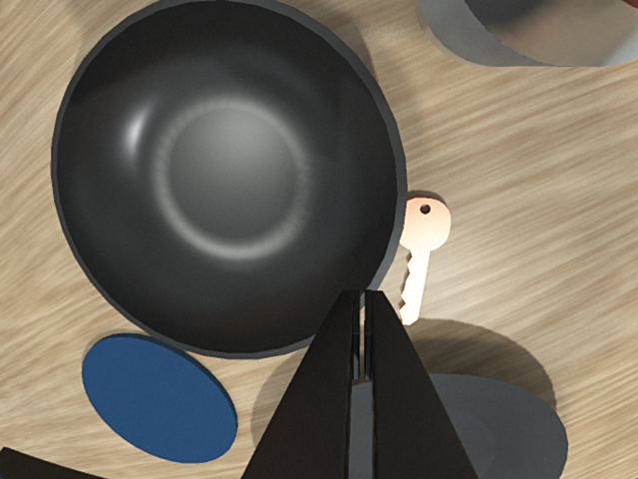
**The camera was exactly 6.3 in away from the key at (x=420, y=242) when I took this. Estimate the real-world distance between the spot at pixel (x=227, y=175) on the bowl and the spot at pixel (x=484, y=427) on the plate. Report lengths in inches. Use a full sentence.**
Measured in 3D, the distance from the spot at pixel (x=227, y=175) on the bowl to the spot at pixel (x=484, y=427) on the plate is 6.8 in.

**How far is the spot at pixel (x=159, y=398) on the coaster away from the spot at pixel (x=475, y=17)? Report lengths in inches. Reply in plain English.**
Straight-line distance, the spot at pixel (x=159, y=398) on the coaster to the spot at pixel (x=475, y=17): 8.7 in.

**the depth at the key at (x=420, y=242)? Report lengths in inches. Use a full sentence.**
The z-distance from the camera to the key at (x=420, y=242) is 6.3 in.

